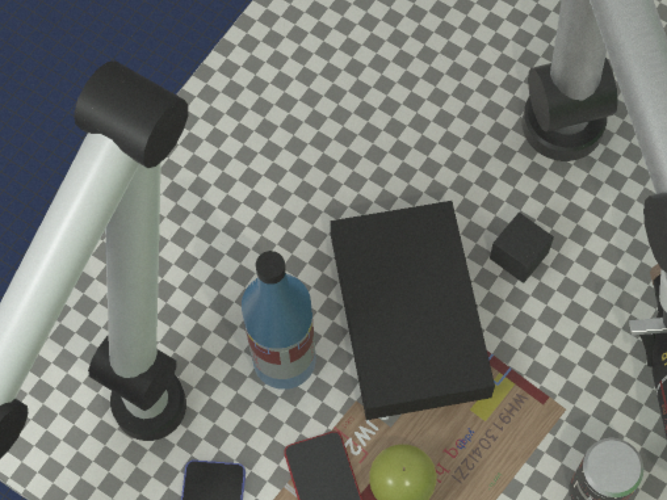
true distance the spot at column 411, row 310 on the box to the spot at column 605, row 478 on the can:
1 foot
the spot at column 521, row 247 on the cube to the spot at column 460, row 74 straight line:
0.9 feet
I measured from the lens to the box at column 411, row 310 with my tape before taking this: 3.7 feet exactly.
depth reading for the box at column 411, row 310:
3.7 feet
